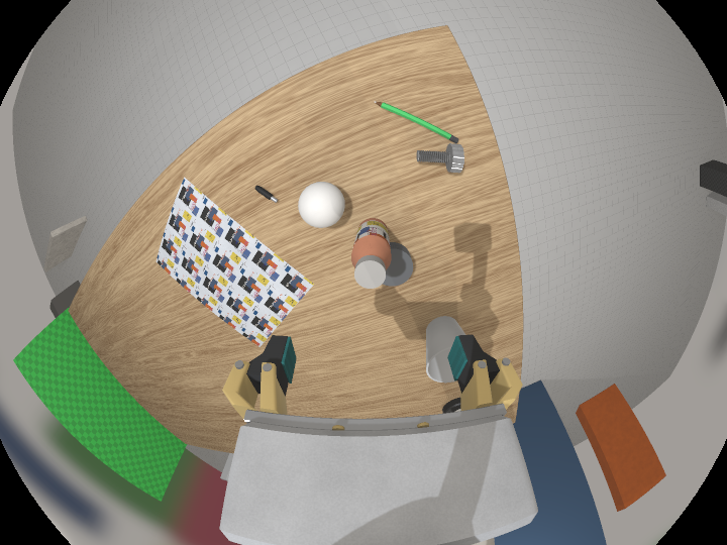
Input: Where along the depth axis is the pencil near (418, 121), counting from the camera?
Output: Its depth is about 275 mm.
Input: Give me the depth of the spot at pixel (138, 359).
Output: Depth: 586 mm.
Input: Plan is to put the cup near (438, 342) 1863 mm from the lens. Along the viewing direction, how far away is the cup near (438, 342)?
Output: Somewhere near 353 mm.
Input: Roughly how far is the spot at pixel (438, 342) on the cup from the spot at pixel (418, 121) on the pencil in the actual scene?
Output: It comes to 313 mm.
